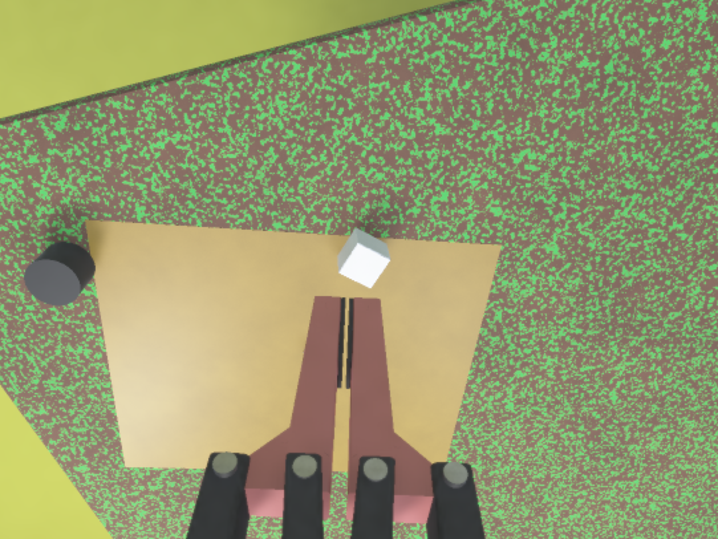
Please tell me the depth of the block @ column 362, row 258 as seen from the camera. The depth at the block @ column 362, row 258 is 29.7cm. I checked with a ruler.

29.7cm.

